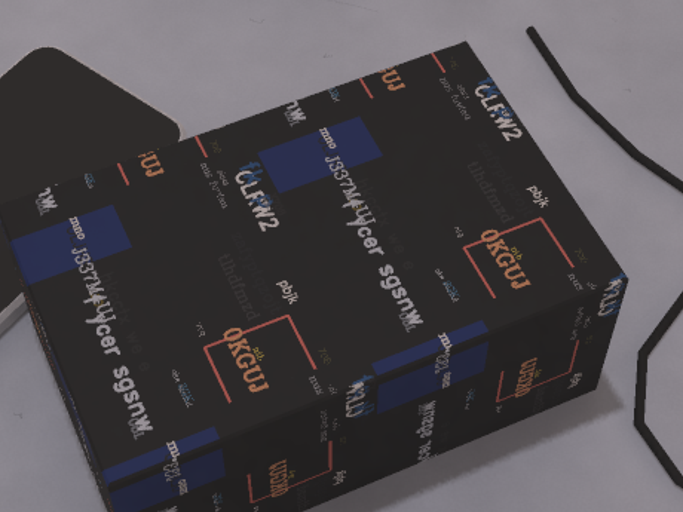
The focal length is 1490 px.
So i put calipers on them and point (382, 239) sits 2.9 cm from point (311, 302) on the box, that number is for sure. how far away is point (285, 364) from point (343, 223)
Approx. 4.9 cm.
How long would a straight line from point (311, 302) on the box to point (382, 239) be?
2.9 cm.
